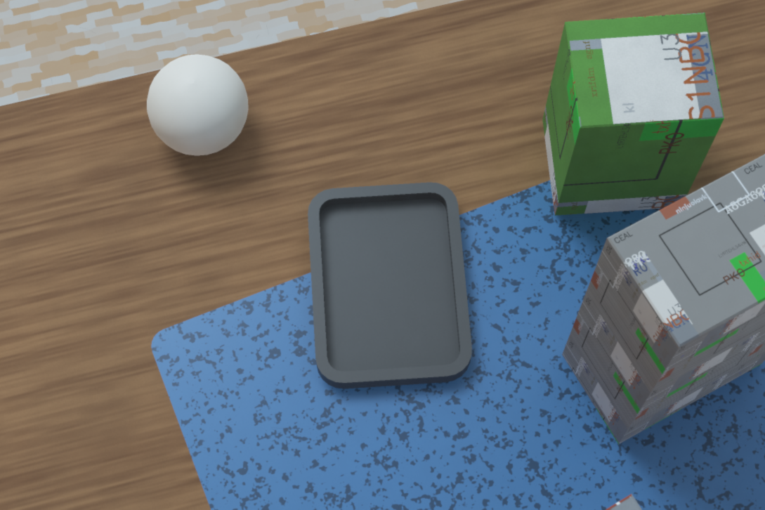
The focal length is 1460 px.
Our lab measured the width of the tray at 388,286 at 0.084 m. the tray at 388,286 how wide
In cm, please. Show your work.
Physical span = 8.4 cm (your figure)
Answer: 8.4 cm
